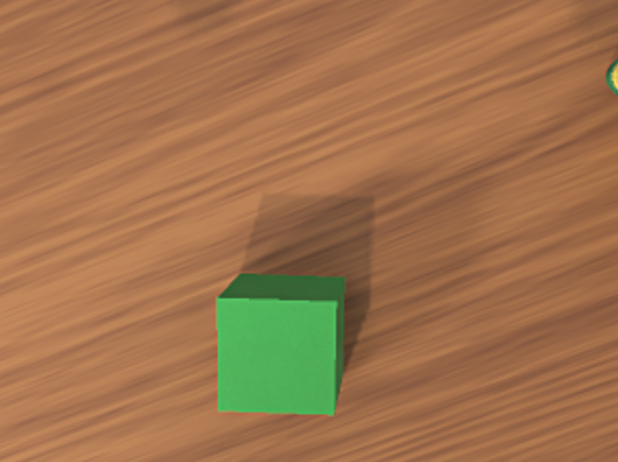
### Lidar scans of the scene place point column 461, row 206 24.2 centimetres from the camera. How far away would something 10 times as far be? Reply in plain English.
Going by the figure you gave, it's 242 centimetres.

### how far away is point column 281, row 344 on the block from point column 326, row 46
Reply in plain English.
I get 8.3 centimetres.

